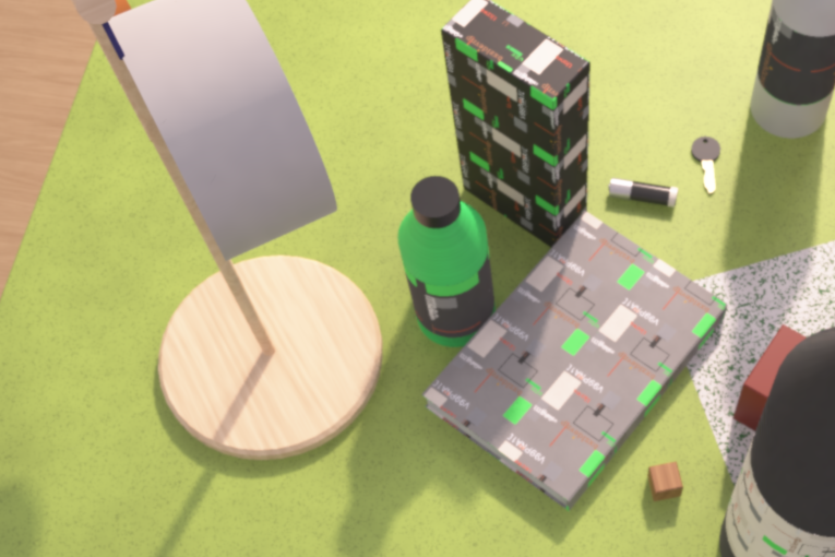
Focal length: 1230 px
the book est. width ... 130 millimeters
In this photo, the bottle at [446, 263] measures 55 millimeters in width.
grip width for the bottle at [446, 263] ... 55 millimeters
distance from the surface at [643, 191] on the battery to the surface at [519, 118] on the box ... 152 millimeters
